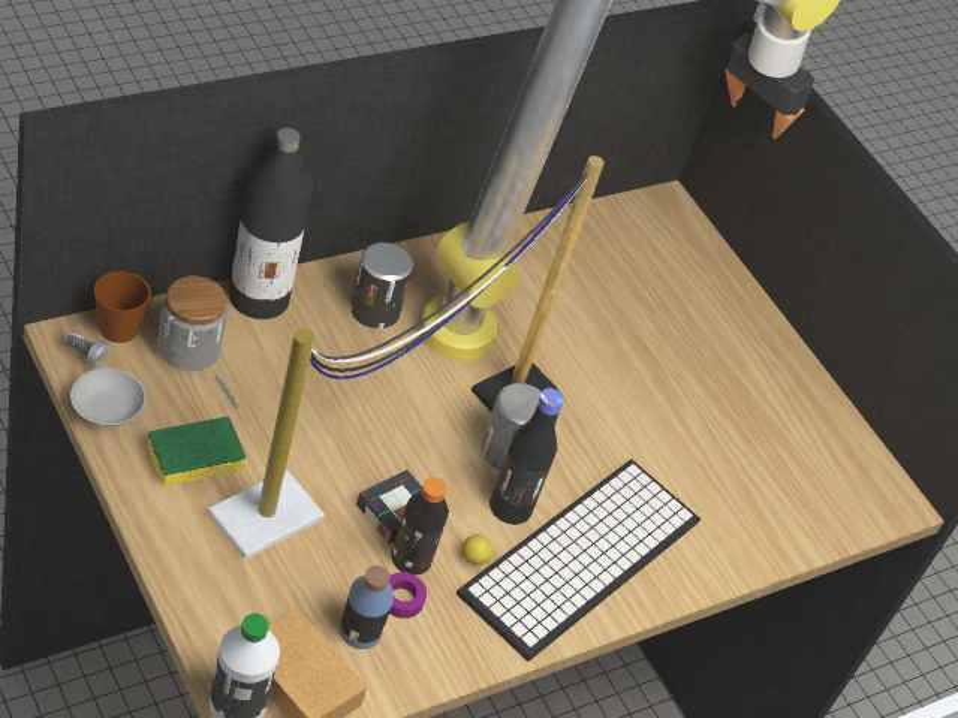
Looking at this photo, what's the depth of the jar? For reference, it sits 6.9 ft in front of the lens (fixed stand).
It's 6.9 ft, as stated.
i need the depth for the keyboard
The depth is 6.9 ft.
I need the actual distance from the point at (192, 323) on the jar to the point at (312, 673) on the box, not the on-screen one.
It comes to 1.5 ft.
